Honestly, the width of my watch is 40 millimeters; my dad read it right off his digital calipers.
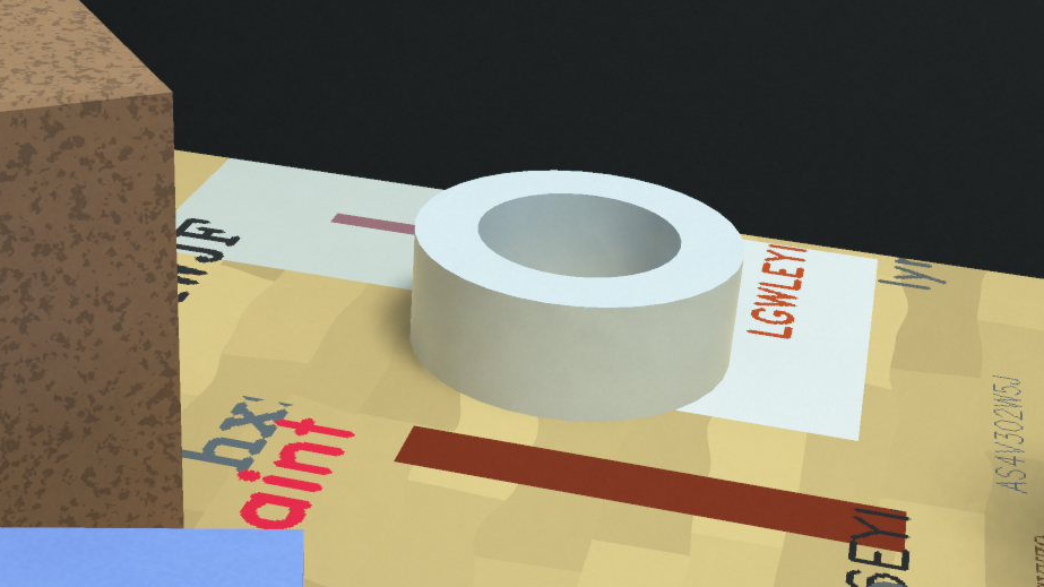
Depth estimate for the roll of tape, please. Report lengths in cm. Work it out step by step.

Actual size ≈ 4.9 cm
Opposite edges: (413, 283), (736, 308)
Size in the image = √((736 − 413)² + (308 − 283)²) = 324 px
Focal length ≈ 1770 px
Distance from the camera = focal length × actual size ÷ size in the image = 1770 × 4.9 ÷ 324 = 26.8 cm
